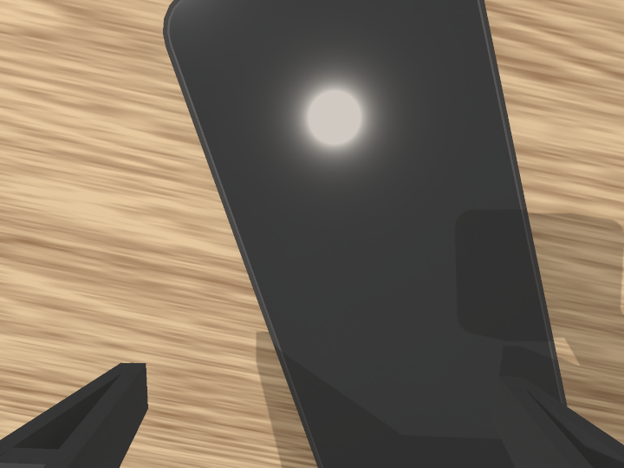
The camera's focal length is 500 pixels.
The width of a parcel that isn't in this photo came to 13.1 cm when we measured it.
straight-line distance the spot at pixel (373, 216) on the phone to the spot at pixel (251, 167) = 3.2 cm
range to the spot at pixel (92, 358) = 14.5 cm
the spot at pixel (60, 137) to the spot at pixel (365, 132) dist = 7.8 cm
